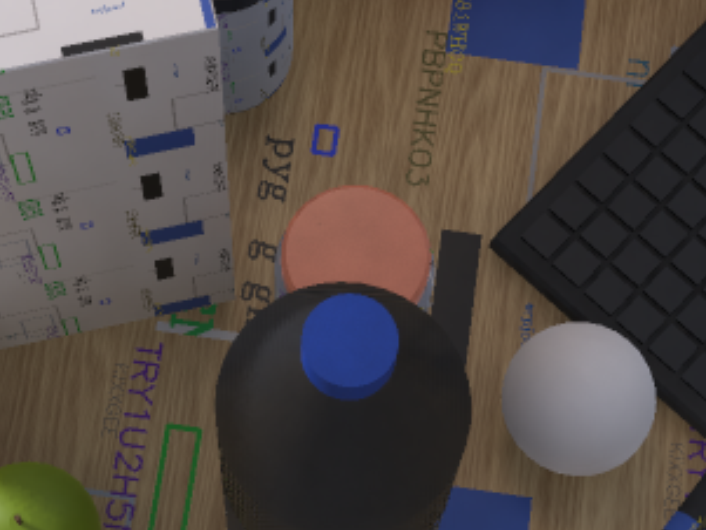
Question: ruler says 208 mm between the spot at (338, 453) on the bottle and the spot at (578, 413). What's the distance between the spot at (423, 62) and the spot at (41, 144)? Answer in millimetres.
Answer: Approx. 269 mm

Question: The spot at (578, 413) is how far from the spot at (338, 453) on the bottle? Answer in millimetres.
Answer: 208 mm

